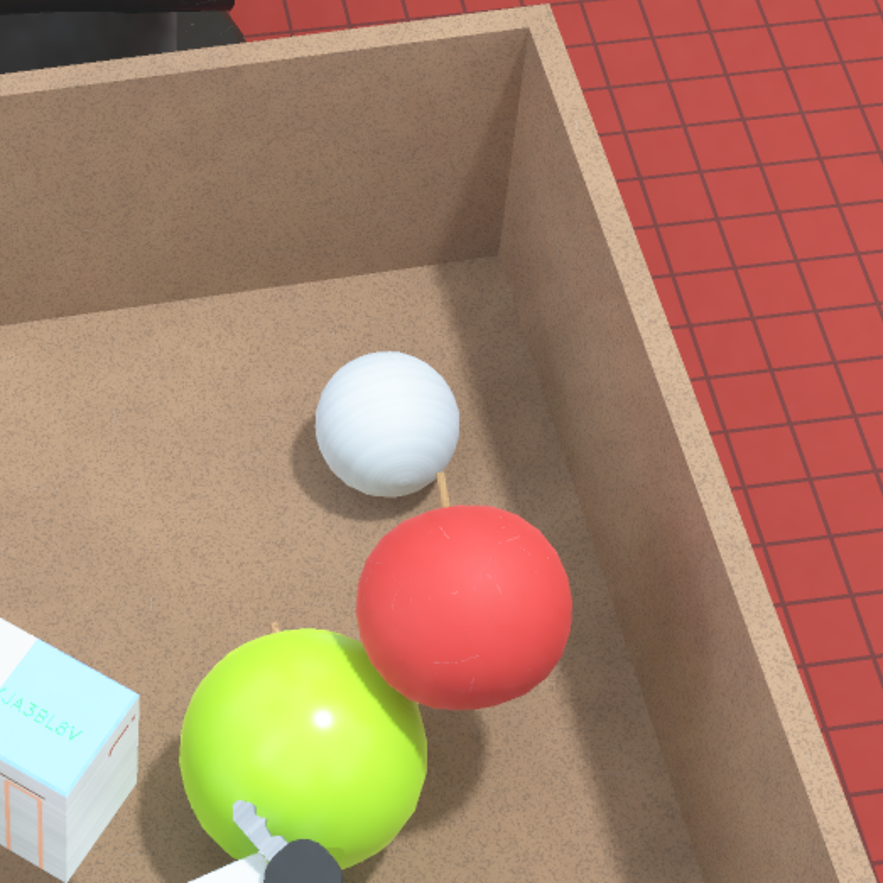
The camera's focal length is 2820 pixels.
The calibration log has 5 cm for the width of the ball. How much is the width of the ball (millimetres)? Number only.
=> 50
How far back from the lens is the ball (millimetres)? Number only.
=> 984
